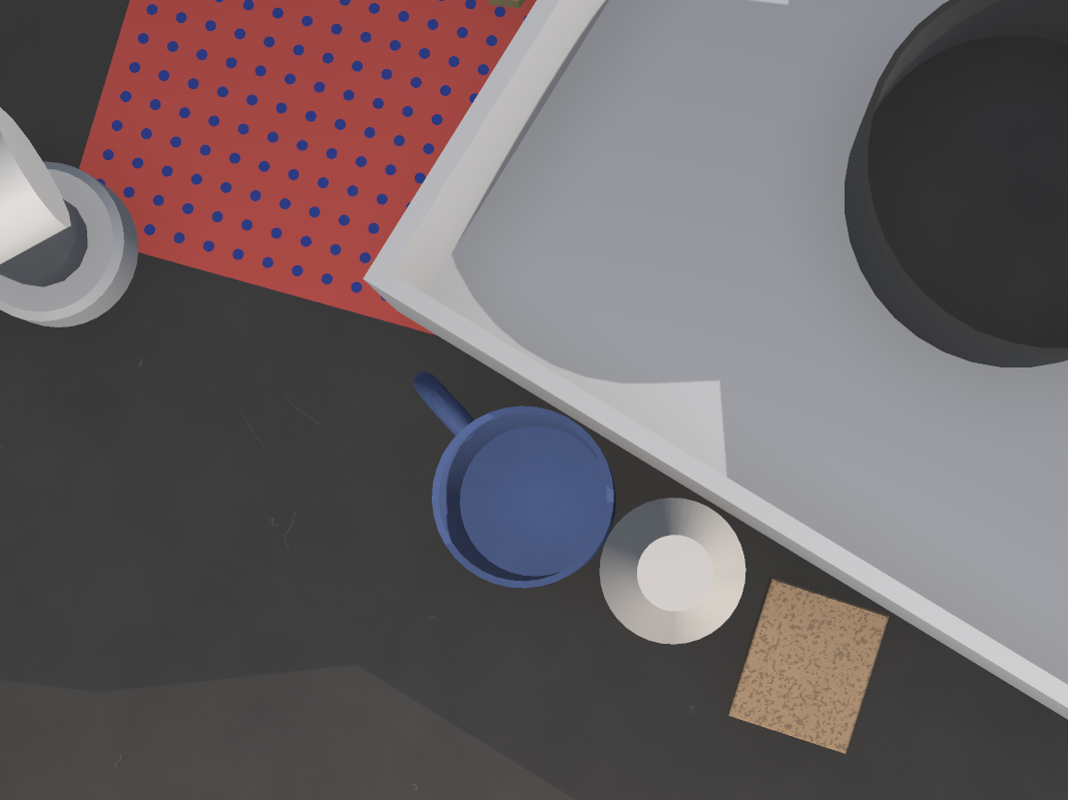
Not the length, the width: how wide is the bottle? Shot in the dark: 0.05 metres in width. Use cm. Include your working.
Depth: about 82.5 cm
Endpoints: (621, 519), (724, 622)
Size in pixels = sqrt((724 - 621)^2 + (622 - 519)^2) = 146 px
Focal length: about 1990 px
Actual size = depth * size in pixels / focal length = 82.5 * 146 / 1990 = 6.1 cm
